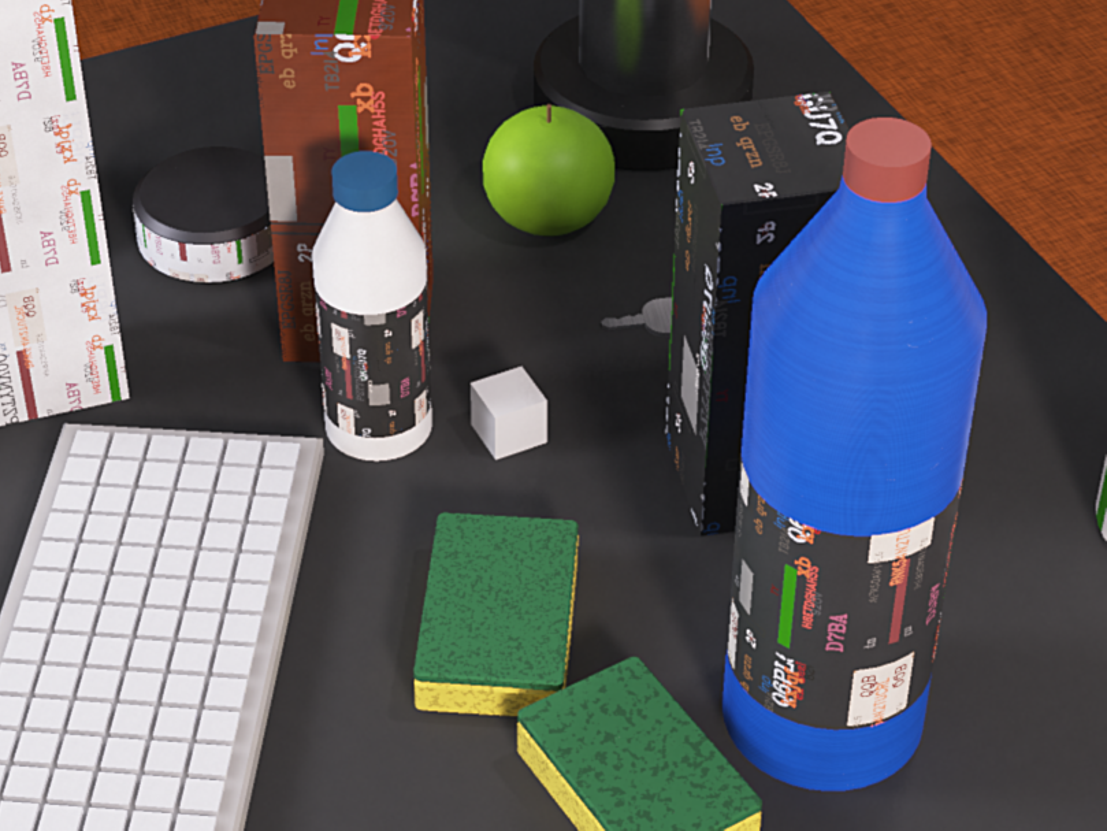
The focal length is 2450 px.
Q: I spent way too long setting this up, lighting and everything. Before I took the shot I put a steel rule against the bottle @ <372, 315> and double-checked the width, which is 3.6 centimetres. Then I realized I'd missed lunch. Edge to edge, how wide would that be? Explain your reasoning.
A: True span = 3.6 cm (given)
Answer: 3.6 cm
